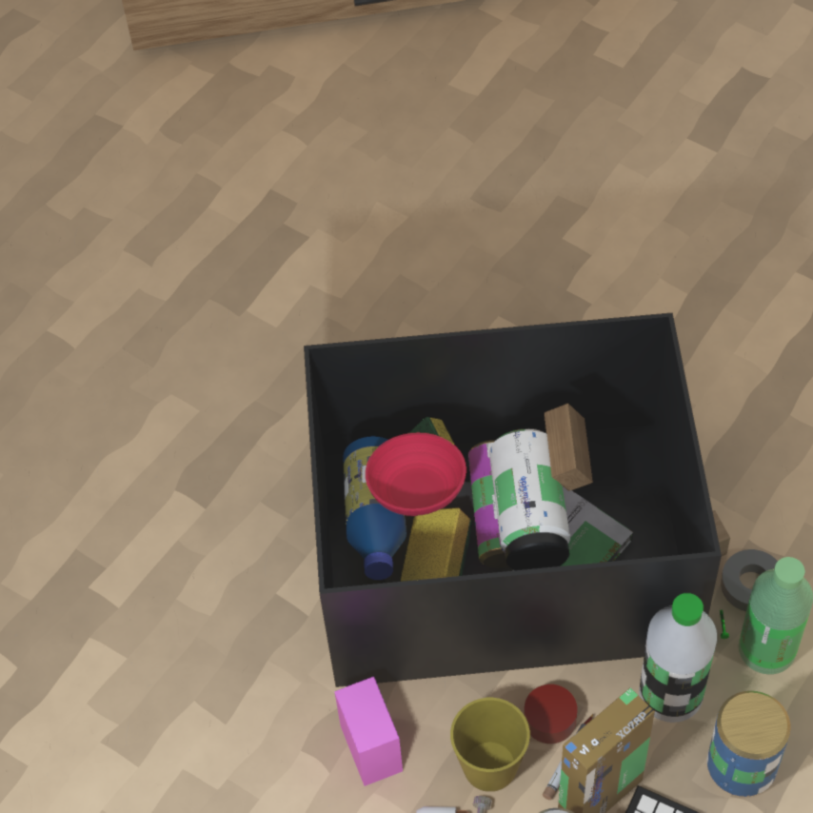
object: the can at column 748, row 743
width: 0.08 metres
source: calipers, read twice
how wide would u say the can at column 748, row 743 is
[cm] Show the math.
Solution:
Actual size ≈ 8.0 cm (your figure)
There's nothing to calculate: the width is 8.0 cm.
